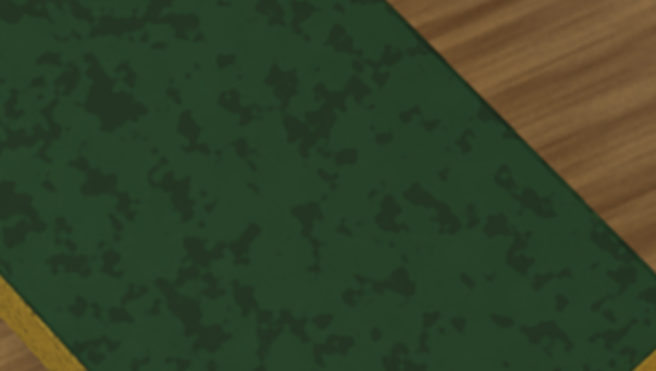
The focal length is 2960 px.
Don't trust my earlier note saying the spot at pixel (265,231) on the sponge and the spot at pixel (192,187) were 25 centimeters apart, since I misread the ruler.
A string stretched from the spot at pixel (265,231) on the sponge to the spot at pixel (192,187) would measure 1 centimeter.
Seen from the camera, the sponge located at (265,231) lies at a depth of 36 centimeters.
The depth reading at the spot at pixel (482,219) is 36 centimeters.
